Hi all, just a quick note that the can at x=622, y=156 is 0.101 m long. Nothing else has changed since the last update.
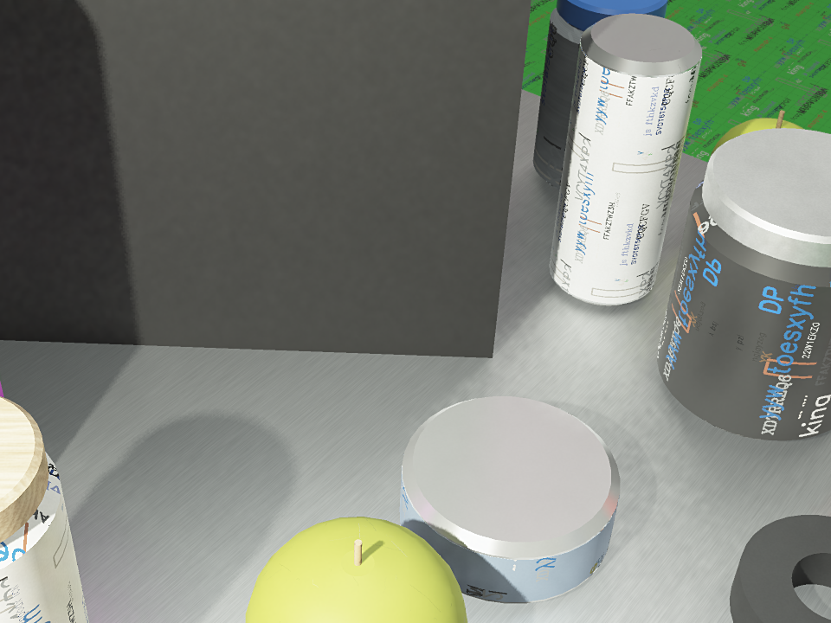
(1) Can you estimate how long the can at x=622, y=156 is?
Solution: 0.101 m.
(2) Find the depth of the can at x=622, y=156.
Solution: 0.408 m.
